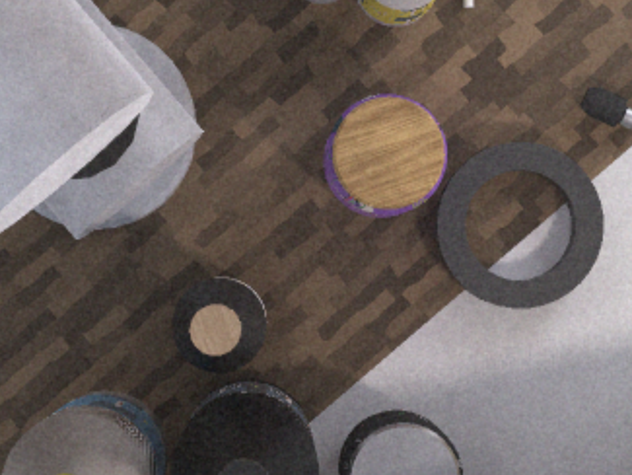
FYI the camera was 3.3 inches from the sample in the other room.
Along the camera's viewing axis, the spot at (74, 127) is 36 inches out.
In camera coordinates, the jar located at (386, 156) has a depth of 54.5 inches.
